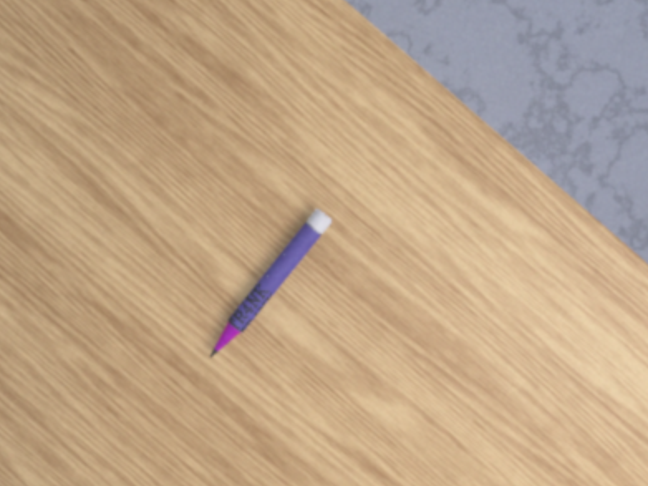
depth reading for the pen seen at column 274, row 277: 405 millimeters
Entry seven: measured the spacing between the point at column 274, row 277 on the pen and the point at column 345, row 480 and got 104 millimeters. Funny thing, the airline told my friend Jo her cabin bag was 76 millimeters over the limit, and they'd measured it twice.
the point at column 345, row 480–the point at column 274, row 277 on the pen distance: 104 millimeters
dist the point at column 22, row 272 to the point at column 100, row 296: 39 millimeters
